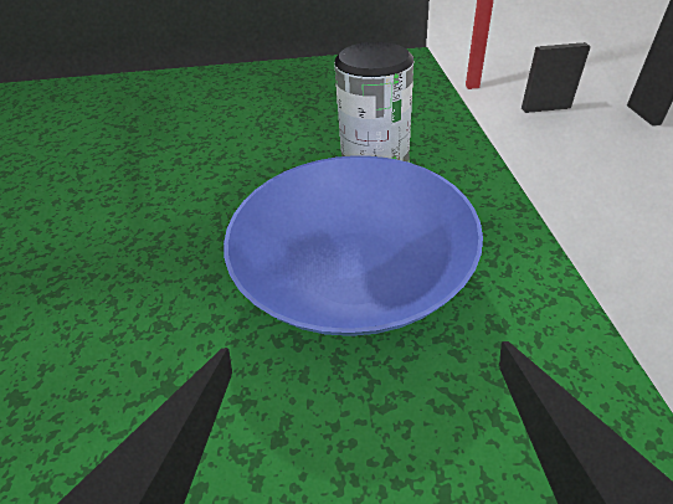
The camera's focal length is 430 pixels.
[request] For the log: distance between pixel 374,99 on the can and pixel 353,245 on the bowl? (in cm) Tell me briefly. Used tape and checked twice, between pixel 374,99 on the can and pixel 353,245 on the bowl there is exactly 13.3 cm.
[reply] From what you told me, 13.3 cm.
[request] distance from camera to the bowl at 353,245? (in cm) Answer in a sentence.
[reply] The depth is 40.3 cm.
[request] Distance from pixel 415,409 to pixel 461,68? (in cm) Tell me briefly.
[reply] Straight line: 276.8 cm.
